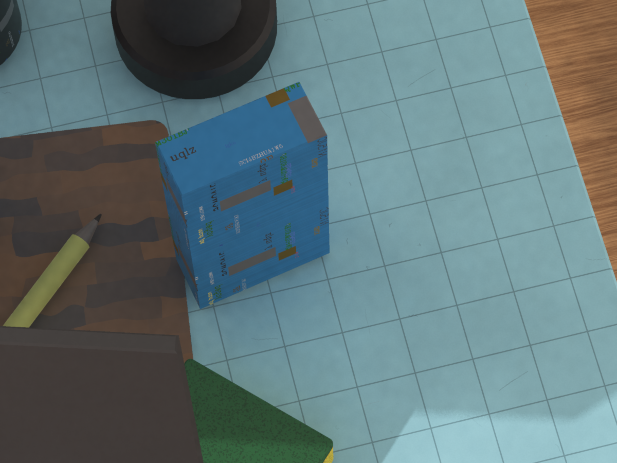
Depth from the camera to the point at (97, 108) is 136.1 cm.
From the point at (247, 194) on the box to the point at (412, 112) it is 19.5 cm.
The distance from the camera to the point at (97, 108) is 136.1 cm.
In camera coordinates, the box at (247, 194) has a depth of 119.4 cm.
